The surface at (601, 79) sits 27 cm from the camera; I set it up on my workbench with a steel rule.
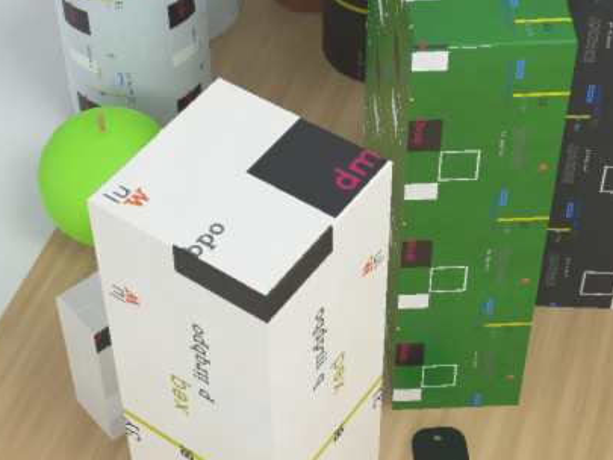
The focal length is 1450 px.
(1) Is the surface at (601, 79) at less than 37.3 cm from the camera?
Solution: Yep
